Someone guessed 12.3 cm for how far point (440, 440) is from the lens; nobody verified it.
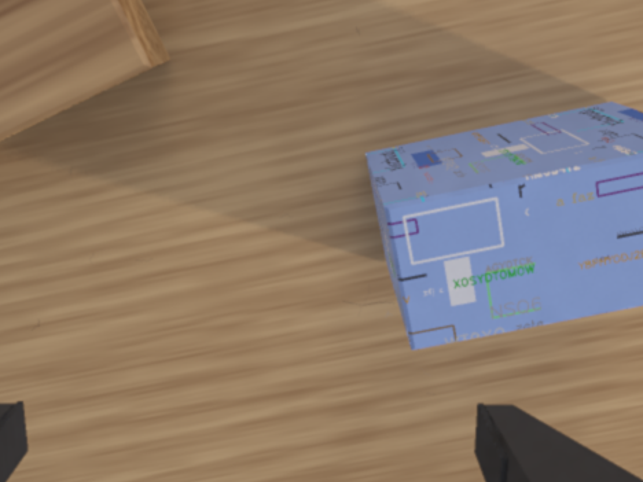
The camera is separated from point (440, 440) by 23.1 cm.
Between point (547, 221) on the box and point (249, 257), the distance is 9 cm.
